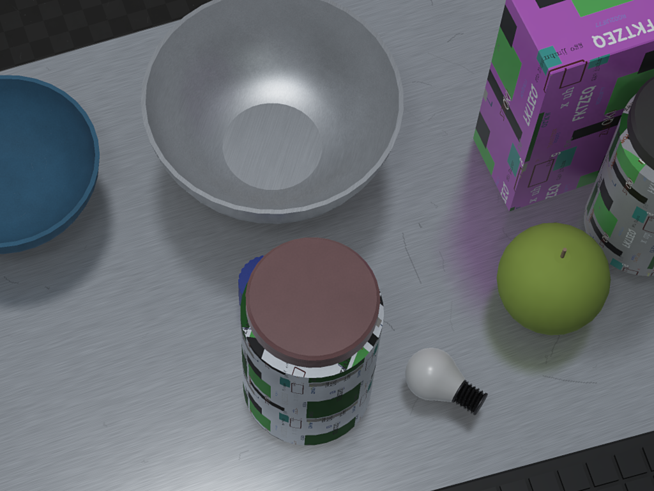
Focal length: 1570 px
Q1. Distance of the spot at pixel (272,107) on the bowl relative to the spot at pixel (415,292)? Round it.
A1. 0.17 m.

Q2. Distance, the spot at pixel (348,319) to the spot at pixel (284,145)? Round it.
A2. 0.24 m.

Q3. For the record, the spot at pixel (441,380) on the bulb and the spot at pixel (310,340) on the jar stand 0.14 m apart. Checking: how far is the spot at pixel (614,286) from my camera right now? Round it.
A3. 1.02 m.

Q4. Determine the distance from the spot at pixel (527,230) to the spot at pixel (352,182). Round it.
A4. 0.12 m.

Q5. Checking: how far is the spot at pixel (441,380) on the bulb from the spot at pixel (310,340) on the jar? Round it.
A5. 0.14 m.

